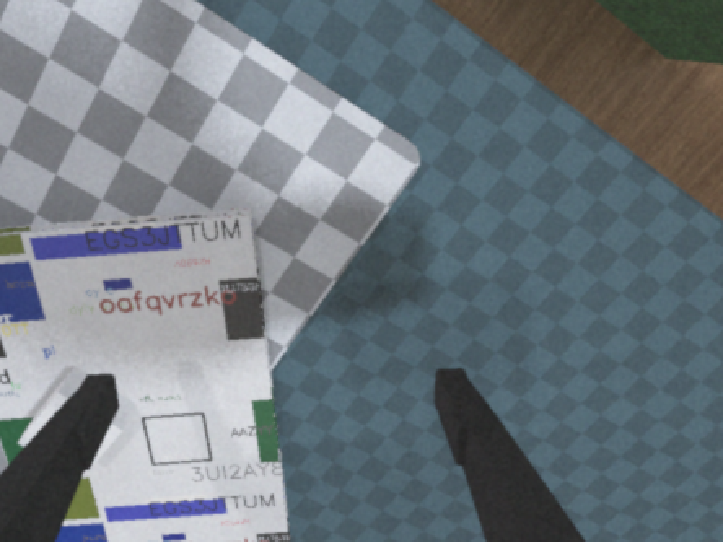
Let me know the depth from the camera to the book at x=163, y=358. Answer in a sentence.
The distance from the camera to the book at x=163, y=358 is 232 mm.
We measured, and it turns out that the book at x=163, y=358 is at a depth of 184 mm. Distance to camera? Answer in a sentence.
The z-distance from the camera to the book at x=163, y=358 is 184 mm.
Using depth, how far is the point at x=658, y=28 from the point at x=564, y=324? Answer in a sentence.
Between the point at x=658, y=28 and the point at x=564, y=324, the distance is 733 mm.
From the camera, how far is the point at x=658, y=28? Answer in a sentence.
The distance between the lens and the point at x=658, y=28 is 765 mm.
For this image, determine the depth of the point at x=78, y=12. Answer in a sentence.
In camera coordinates, the point at x=78, y=12 has a depth of 141 mm.
